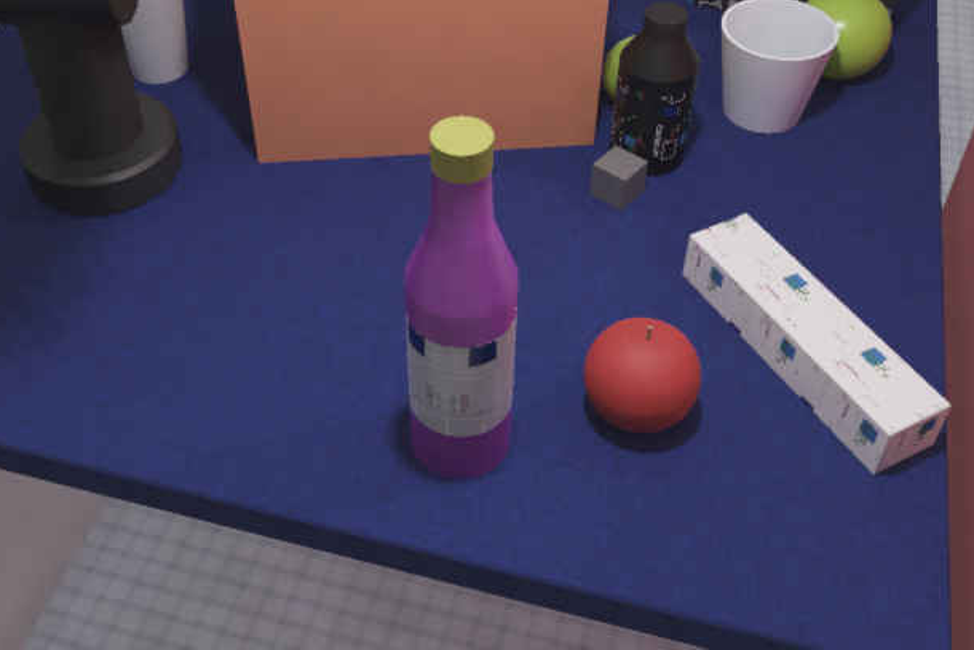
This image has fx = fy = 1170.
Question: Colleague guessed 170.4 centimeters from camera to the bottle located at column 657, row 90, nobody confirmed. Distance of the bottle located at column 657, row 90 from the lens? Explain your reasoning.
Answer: Real size ≈ 11.7 cm
Endpoints: (643, 159), (669, 2)
Apparent size = sqrt((669 - 643)^2 + (159 - 2)^2) = 159 px
Distance from the camera = focal length * real size / apparent size = 1170 * 11.7 / 159 = 86.1 cm
